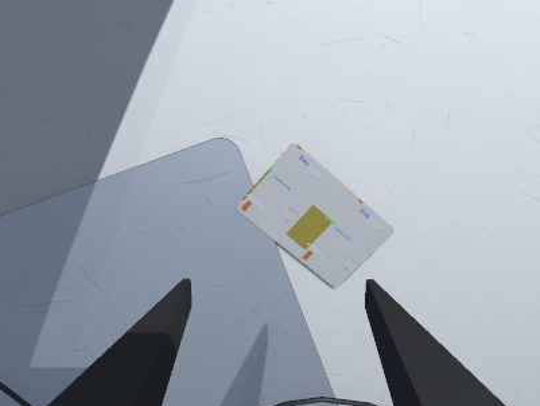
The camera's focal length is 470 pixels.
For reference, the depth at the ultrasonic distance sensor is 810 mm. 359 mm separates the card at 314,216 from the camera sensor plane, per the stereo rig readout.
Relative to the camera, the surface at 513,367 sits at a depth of 414 mm.
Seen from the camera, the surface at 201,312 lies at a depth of 386 mm.
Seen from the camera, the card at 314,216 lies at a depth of 359 mm.
